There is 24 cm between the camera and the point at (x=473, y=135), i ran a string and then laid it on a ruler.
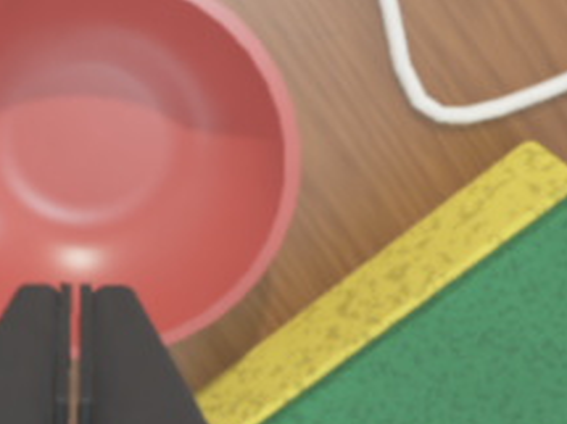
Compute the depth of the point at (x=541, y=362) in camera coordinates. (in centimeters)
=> approximately 22.5 cm
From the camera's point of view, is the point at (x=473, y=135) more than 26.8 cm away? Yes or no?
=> no
